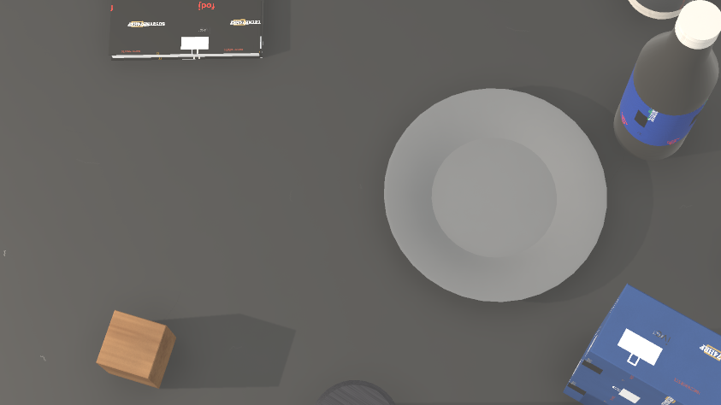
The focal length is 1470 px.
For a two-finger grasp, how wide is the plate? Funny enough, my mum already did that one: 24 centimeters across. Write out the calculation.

Physical size = 24.0 cm (given)
Answer: 24.0 cm
